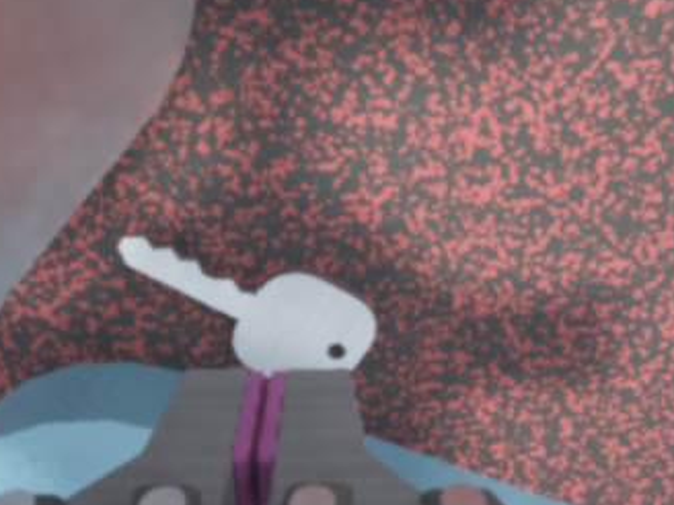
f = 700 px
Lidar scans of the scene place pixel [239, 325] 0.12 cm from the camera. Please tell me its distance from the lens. It looks closer to 13.6 cm, so I'd double-check that 0.12 cm.
